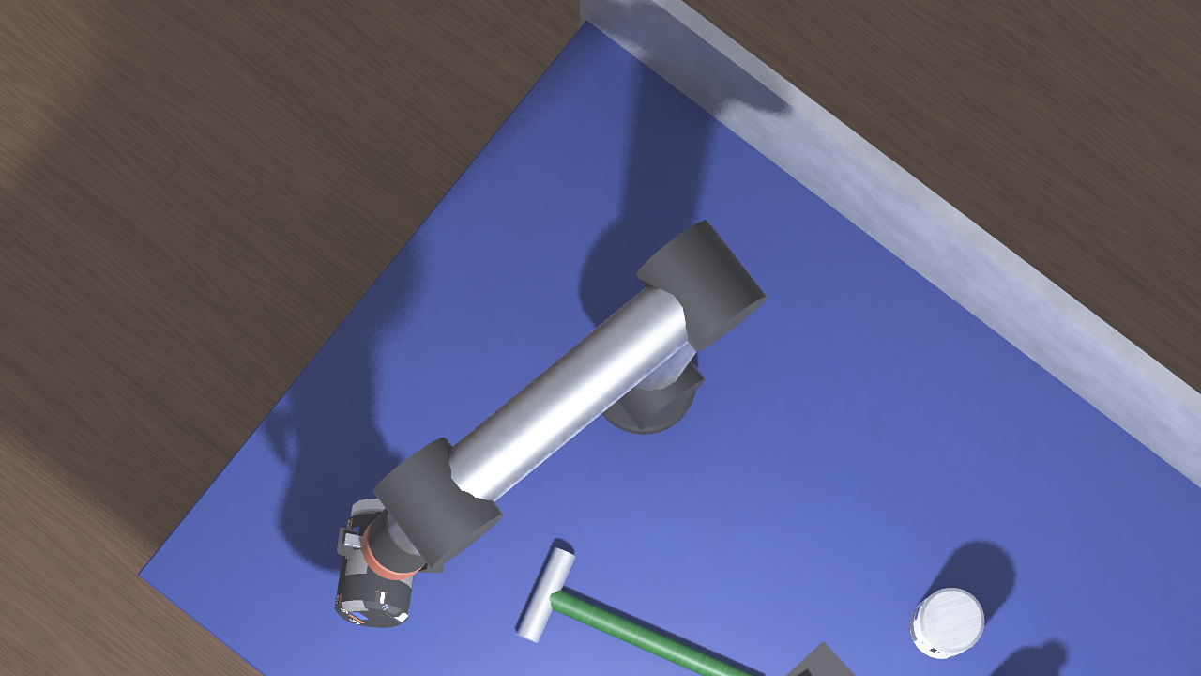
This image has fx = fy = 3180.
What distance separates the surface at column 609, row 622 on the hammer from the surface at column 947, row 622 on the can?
about 0.39 metres
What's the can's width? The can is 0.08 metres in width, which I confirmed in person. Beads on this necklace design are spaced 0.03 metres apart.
0.08 metres
